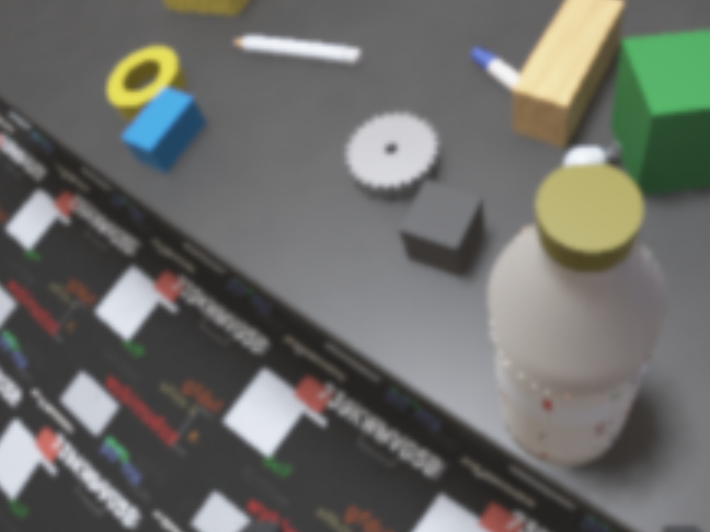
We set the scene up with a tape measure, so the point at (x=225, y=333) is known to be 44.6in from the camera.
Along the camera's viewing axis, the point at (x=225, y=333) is 44.6in out.
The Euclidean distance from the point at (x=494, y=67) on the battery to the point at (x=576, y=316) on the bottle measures 11.2in.
